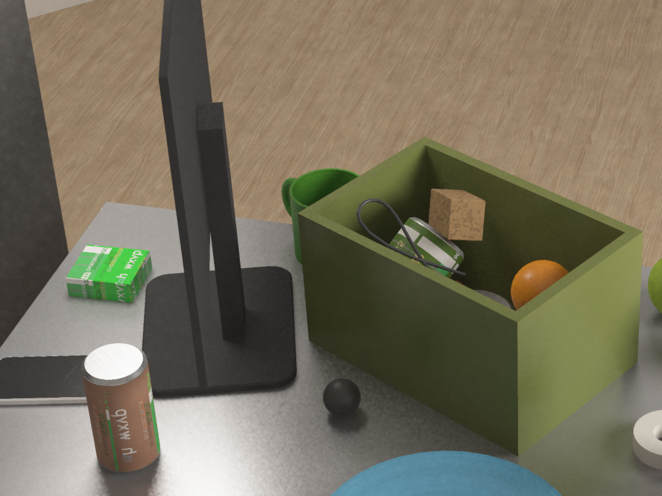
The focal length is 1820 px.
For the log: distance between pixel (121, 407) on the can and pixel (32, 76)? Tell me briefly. Close to 0.57 m.
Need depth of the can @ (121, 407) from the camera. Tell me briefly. 1.8 m from the camera.
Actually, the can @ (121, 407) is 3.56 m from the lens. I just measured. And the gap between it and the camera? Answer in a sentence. It's 3.56 m away.
